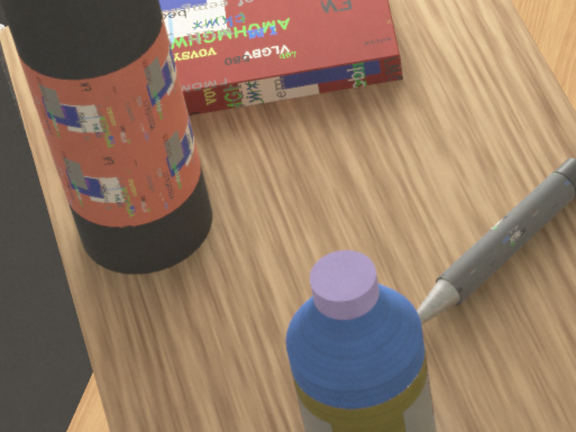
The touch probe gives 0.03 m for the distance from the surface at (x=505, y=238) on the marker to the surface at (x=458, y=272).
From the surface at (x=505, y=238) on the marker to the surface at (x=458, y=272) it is 0.03 m.
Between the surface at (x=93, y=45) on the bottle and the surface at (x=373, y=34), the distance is 0.217 m.
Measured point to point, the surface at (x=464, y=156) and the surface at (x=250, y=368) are 0.161 m apart.
